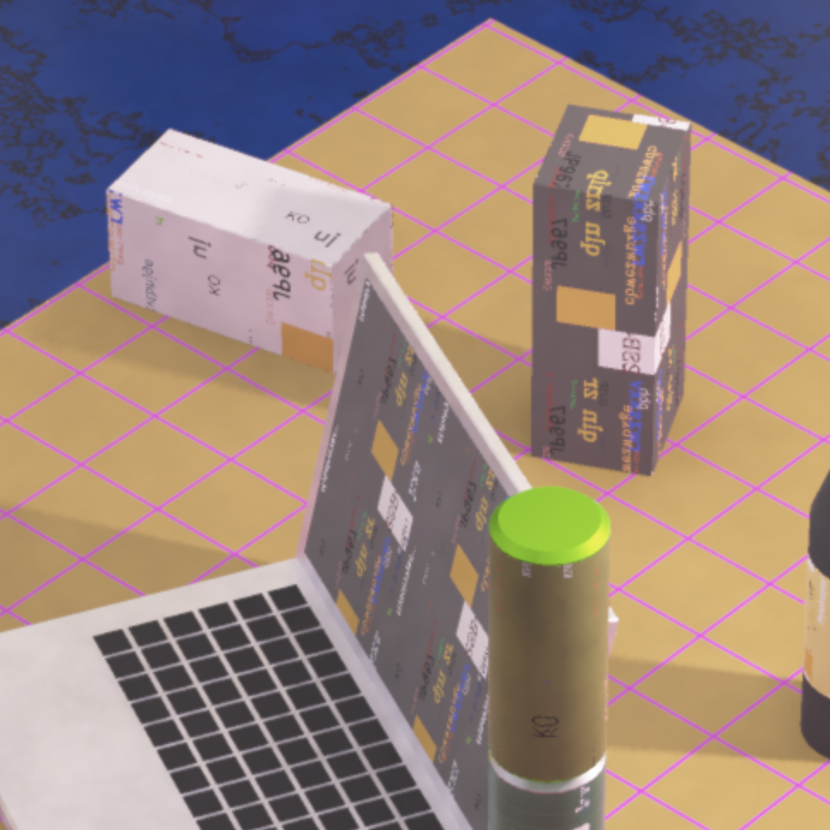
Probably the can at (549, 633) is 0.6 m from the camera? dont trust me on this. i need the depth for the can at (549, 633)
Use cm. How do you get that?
True size ≈ 5.2 cm
Edges: (488, 634), (607, 634)
Size in pixels = 607 − 488 = 119 px
Focal length ≈ 6370 px
Depth = focal length × true size ÷ size in pixels = 6370 × 5.2 ÷ 119 = 278.4 cm
